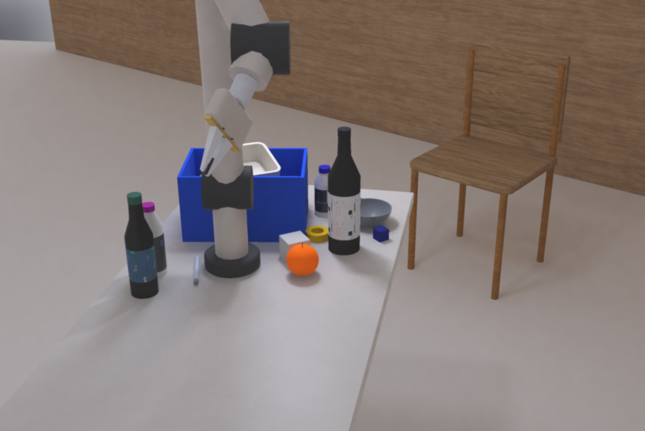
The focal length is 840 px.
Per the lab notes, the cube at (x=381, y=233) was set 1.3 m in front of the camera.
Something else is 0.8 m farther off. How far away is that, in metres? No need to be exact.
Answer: 2.1 m
